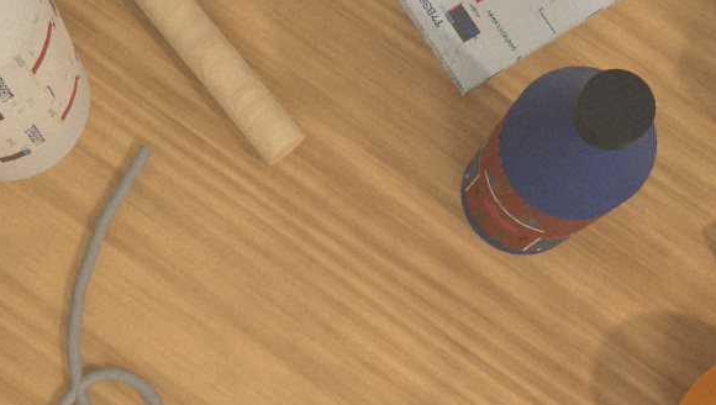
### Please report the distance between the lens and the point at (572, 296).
636 mm

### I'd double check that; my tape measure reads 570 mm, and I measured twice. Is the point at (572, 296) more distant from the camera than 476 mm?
Yes

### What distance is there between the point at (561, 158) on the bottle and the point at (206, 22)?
194 mm

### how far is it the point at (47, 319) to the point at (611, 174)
263 mm

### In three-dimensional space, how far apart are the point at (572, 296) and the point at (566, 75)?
141 mm

